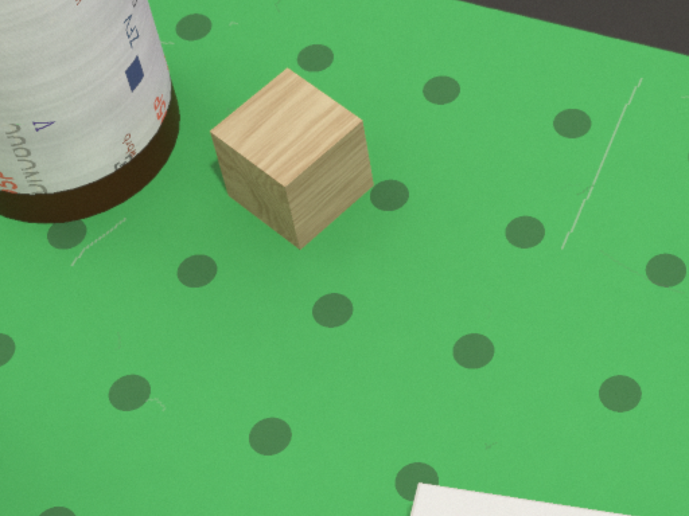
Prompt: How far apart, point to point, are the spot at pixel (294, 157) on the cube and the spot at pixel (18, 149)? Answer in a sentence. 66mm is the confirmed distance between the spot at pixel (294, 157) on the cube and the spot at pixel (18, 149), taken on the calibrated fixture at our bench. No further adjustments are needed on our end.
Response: It comes to 66mm.

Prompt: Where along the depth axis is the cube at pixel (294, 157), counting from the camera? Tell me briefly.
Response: Depth: 423mm.

